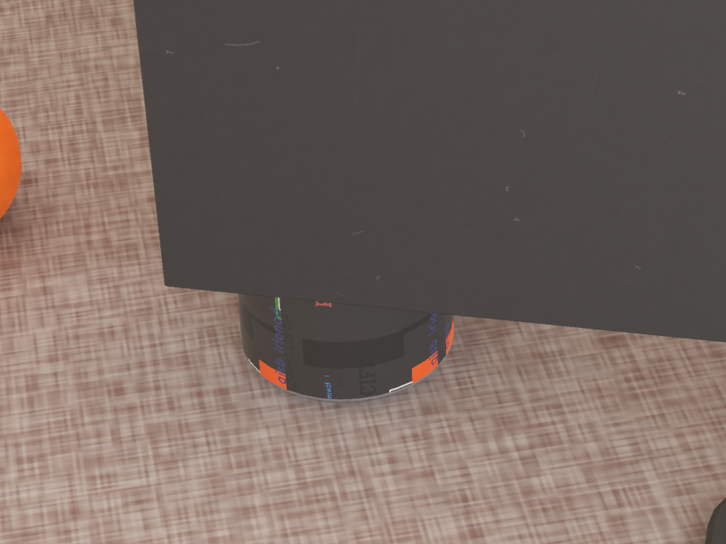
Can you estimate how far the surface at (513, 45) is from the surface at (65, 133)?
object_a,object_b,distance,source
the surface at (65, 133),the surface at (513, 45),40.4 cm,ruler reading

40.4 cm

